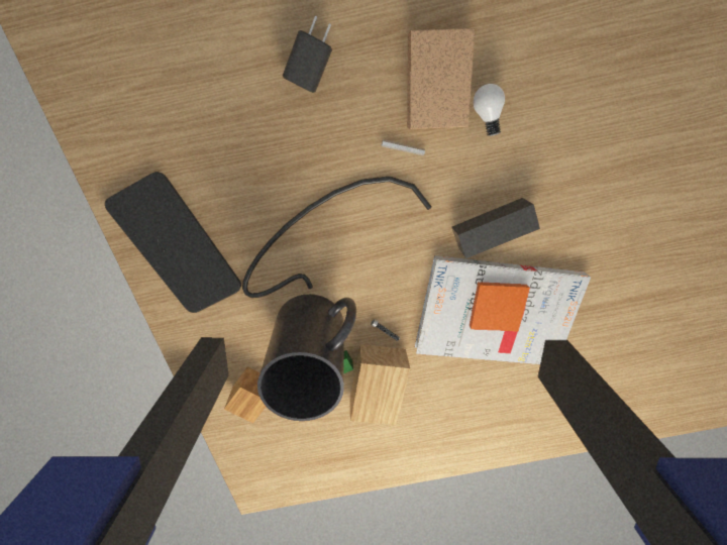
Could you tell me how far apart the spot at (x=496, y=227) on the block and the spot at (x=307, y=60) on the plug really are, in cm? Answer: approximately 23.5 cm
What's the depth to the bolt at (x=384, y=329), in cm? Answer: approximately 47.8 cm
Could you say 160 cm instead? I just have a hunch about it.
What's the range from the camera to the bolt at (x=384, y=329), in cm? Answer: approximately 47.8 cm
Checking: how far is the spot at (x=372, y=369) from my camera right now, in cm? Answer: approximately 46.1 cm
